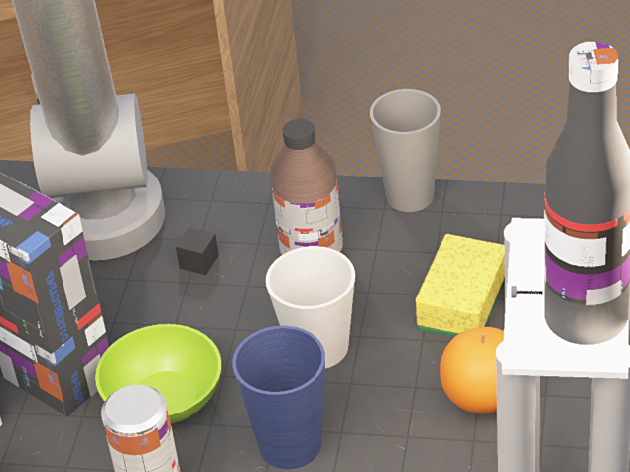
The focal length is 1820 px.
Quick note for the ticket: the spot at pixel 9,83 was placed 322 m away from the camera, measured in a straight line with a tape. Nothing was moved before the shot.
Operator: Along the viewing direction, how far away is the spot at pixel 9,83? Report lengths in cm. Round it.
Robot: That 322 m doesn't fit this picture. I'd estimate 322 cm.
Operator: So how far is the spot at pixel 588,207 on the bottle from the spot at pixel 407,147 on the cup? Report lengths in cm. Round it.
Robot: 61 cm
